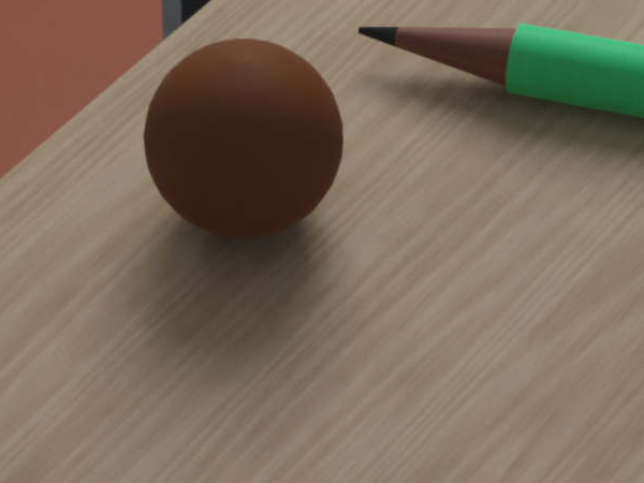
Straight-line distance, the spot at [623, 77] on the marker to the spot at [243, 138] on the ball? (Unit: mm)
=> ~96 millimetres.
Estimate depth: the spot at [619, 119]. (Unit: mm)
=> ~637 millimetres.
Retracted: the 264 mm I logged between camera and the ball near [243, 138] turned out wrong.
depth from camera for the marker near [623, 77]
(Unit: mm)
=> ~627 millimetres.
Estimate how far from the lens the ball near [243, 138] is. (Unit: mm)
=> ~581 millimetres.
